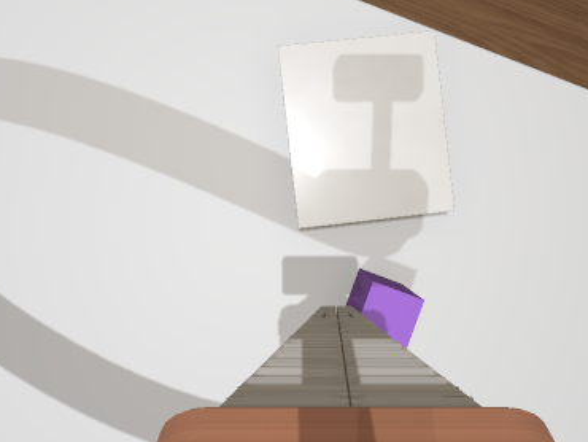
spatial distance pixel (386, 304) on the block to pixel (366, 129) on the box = 16cm
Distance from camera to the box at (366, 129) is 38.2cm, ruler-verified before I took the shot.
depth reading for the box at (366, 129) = 38.2cm
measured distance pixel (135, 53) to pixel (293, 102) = 16.8cm
